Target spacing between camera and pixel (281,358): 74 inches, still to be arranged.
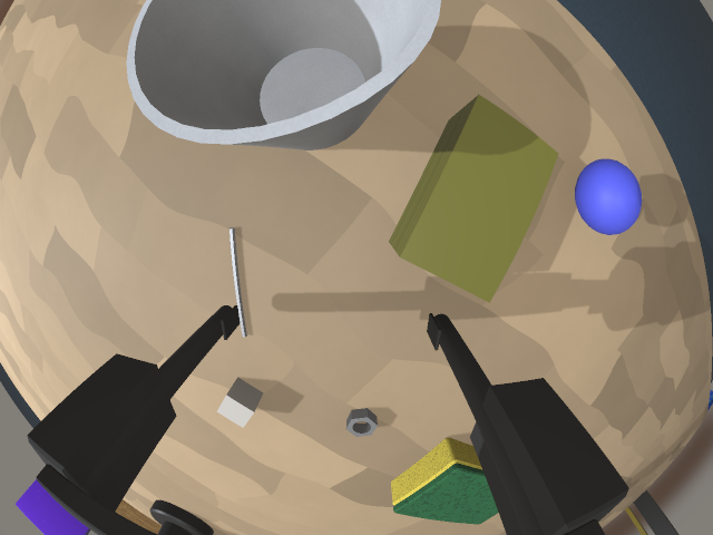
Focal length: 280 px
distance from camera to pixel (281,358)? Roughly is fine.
6 inches
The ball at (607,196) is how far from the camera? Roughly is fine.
3 inches
